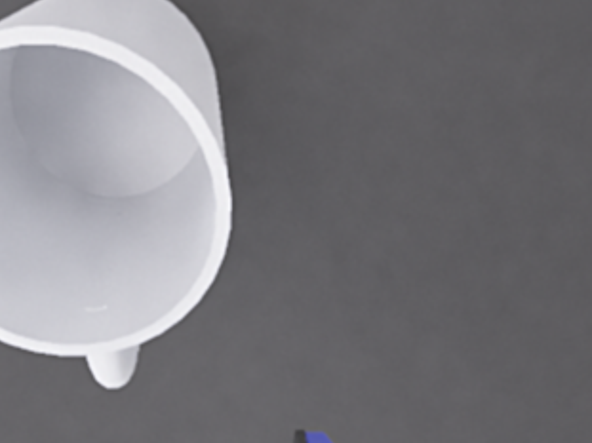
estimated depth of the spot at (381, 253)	28 centimeters
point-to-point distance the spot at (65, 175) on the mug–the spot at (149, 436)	14.1 centimeters
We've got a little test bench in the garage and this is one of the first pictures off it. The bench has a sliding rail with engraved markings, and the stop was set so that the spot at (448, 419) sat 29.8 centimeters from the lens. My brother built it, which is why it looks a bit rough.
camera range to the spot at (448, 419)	29.8 centimeters
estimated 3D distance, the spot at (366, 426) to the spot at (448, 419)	3.7 centimeters
